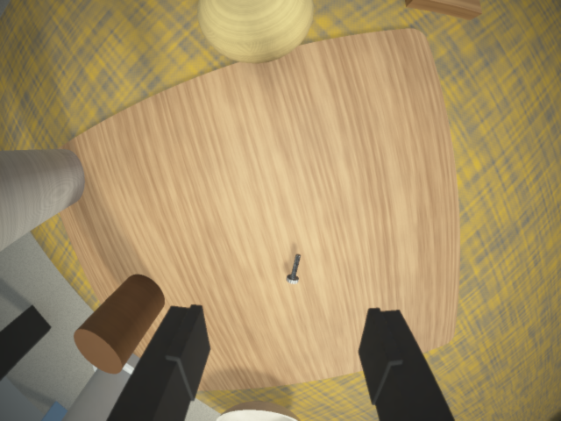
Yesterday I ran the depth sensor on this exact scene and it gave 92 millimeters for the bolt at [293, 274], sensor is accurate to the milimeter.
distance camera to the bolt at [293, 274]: 92 millimeters.
